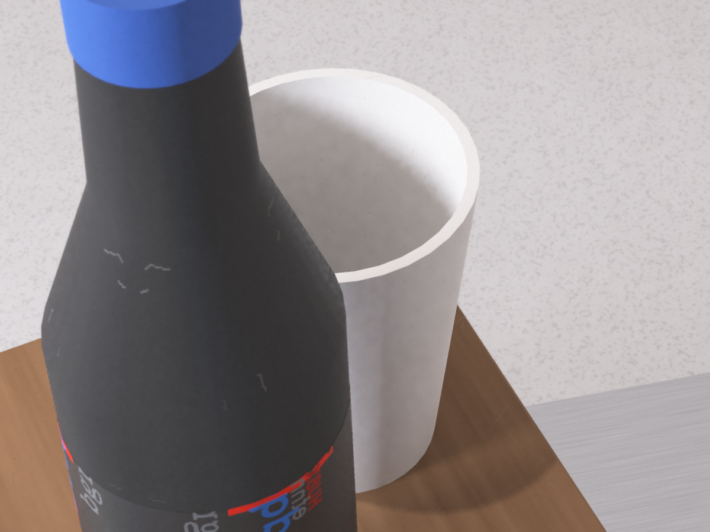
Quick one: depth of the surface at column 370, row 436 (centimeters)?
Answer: 53.5 cm
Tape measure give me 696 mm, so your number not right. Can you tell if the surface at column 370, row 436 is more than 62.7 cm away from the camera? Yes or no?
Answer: Yes
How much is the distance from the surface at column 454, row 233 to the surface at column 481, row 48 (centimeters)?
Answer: 177.2 cm
